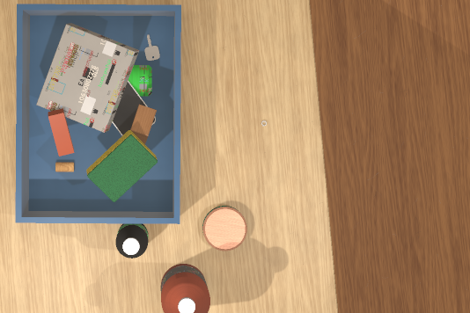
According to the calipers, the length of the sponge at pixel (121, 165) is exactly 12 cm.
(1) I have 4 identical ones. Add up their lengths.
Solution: That would be 48 cm.
